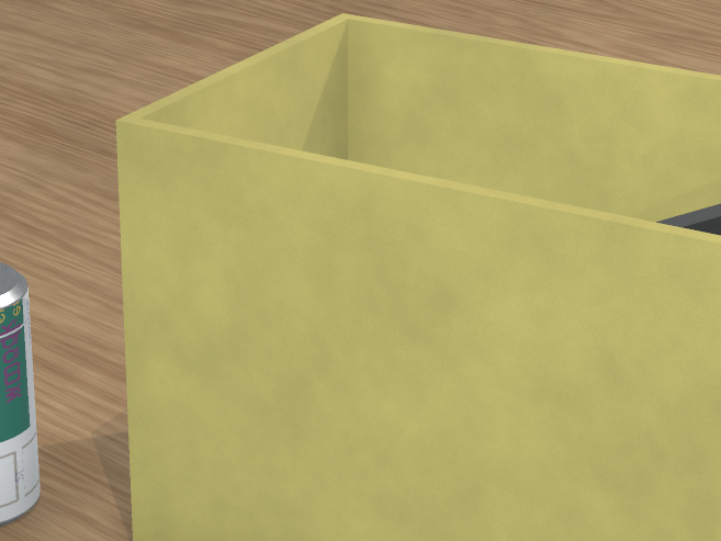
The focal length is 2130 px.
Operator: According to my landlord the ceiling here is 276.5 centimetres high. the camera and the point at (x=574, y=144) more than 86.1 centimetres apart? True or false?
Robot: true
